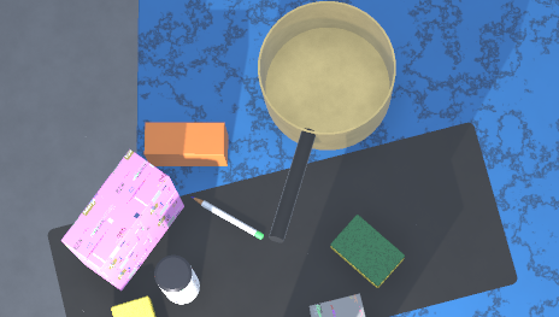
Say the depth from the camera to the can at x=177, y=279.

234 cm.

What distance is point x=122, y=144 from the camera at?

340 cm.

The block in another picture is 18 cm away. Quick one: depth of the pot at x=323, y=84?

253 cm.

